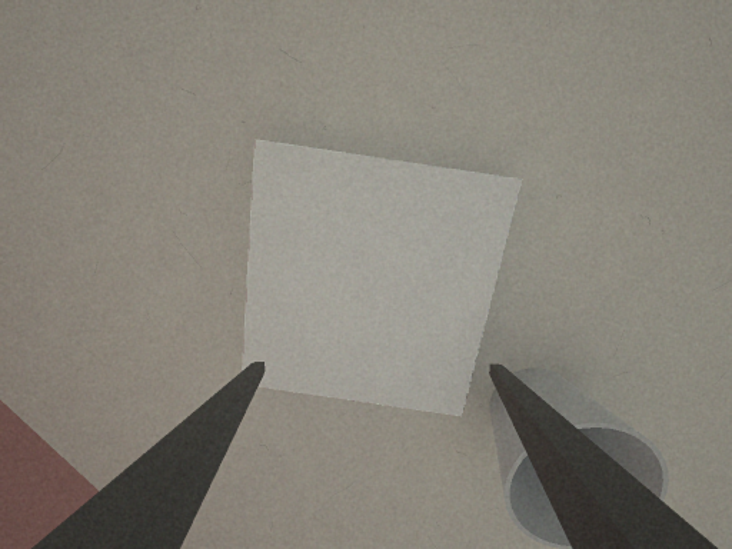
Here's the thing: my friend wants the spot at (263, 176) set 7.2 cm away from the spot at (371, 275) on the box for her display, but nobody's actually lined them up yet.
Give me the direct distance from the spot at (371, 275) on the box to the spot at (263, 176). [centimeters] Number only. 8.9
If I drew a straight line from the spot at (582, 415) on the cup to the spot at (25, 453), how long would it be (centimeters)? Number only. 57.4
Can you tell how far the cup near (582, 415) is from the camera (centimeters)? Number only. 21
